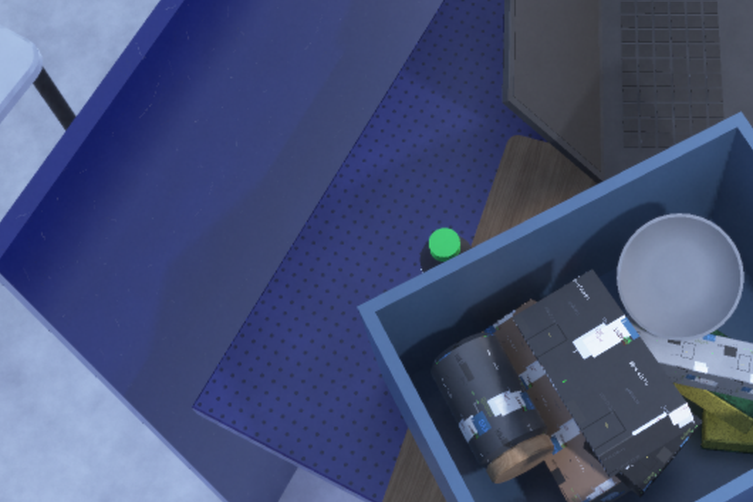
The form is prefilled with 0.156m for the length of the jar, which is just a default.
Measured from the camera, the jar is 1.261m away.
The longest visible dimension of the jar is 0.132m.
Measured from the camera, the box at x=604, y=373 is 1.19m away.
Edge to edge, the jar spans 0.069m.
